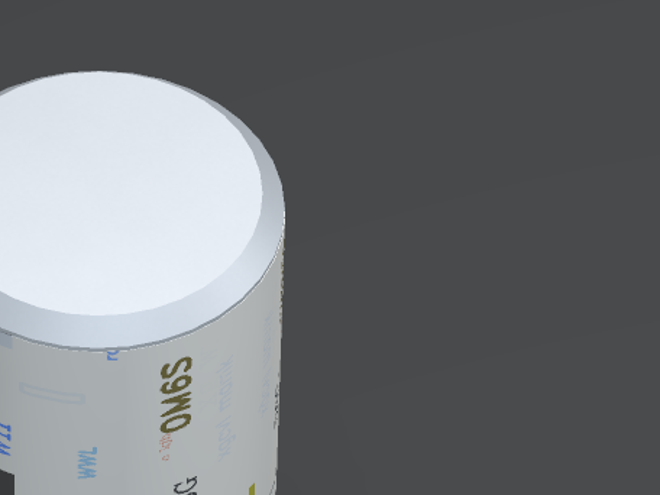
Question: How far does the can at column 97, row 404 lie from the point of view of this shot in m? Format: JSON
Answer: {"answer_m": 1.144}

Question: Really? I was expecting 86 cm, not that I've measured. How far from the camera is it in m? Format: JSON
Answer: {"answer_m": 1.144}

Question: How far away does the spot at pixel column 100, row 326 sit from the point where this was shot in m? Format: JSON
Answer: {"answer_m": 1.132}

